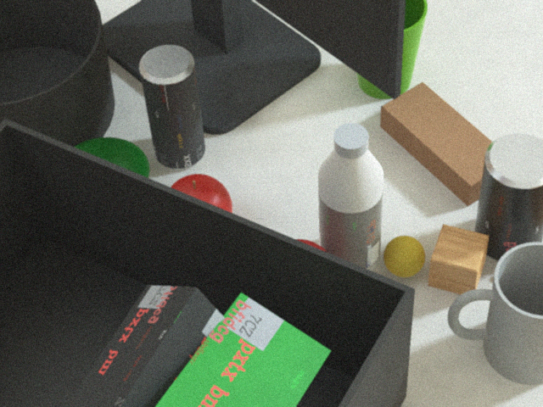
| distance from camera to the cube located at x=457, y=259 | 114.9 cm |
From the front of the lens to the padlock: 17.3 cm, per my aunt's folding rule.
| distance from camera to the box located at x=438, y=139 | 125.6 cm |
